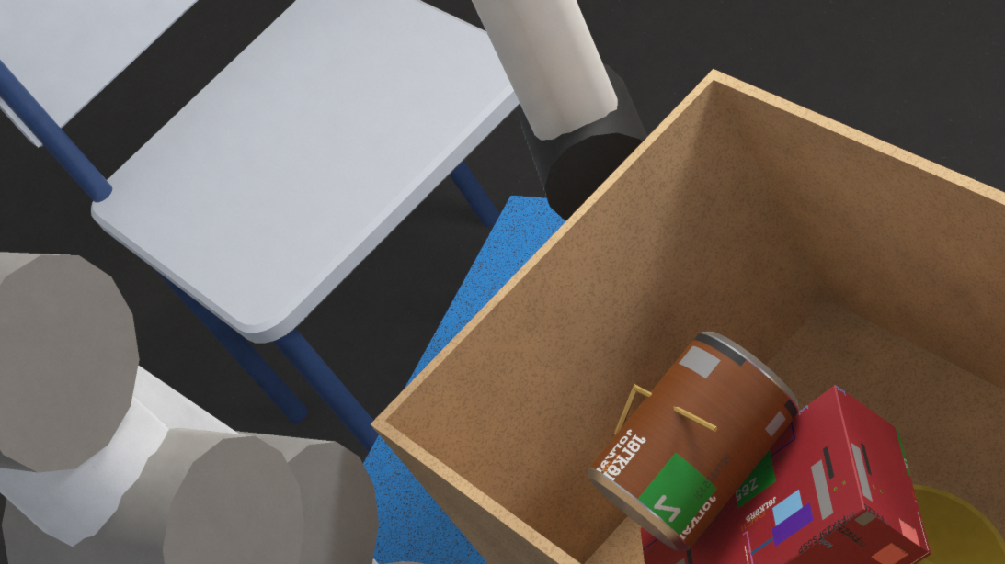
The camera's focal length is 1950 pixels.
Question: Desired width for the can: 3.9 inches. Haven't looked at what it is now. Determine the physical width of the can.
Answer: Approximately 2.9 inches.

